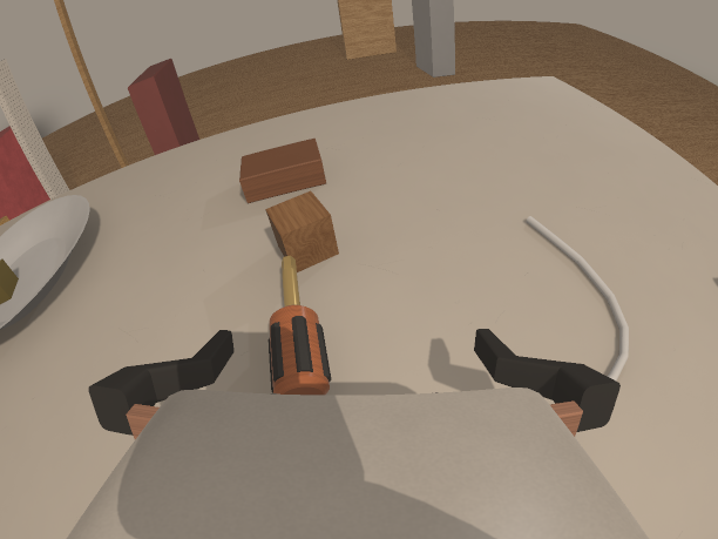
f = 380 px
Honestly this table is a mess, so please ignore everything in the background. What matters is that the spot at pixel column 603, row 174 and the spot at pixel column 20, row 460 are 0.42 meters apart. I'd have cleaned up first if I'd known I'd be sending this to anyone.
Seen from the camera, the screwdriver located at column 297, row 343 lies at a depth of 0.141 meters.
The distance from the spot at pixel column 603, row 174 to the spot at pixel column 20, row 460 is 0.42 meters.
